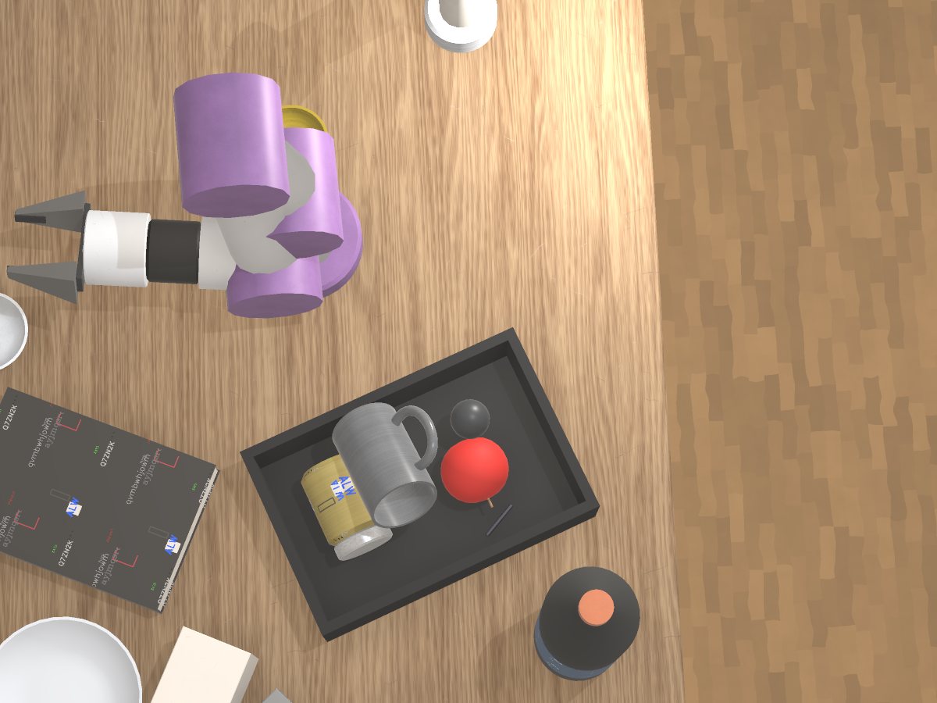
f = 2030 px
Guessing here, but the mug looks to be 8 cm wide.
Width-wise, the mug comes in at 9 cm.
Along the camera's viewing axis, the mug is 195 cm out.
